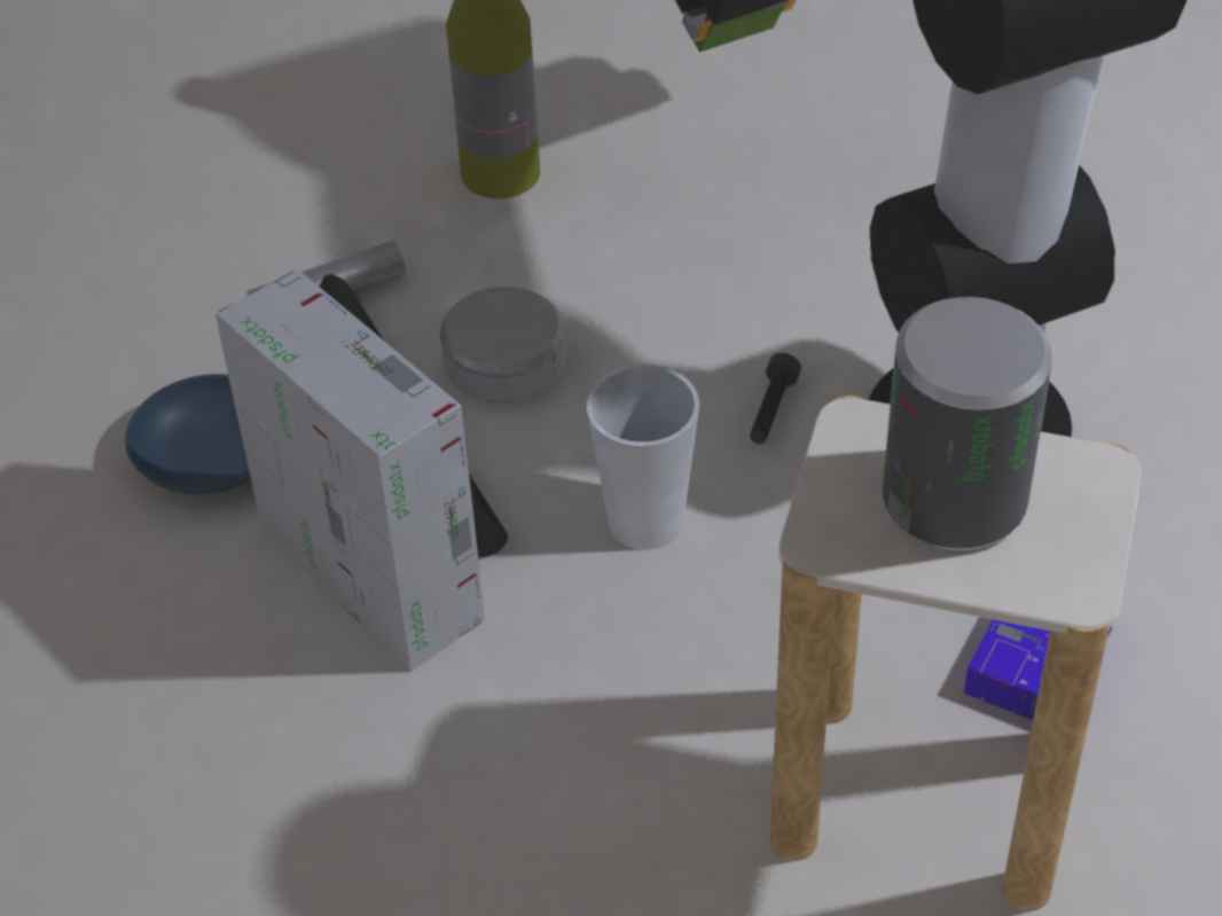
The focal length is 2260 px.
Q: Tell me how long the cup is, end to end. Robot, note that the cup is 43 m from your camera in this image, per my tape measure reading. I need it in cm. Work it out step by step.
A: 43 m can't be right, so I'll go by the picture.
Distance ~ 143.7 cm
Edges: (643, 365), (643, 549)
Apparent size = 549 - 365 = 184 px
Physical size = distance * apparent size / focal length = 143.7 * 184 / 2260 = 11.7 cm
